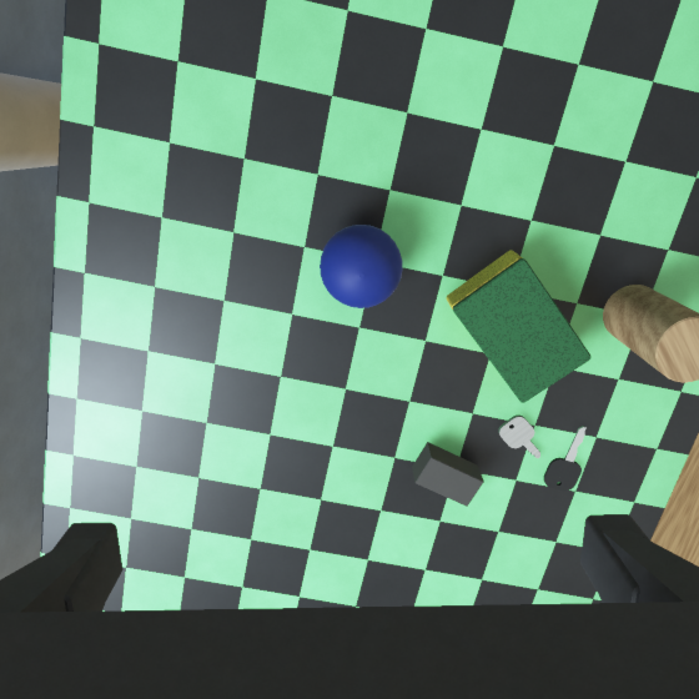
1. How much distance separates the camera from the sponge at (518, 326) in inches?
around 16.6 inches
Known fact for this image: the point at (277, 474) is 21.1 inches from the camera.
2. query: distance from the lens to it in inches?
21.1 inches
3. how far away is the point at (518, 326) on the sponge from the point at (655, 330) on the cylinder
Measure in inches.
around 3.6 inches
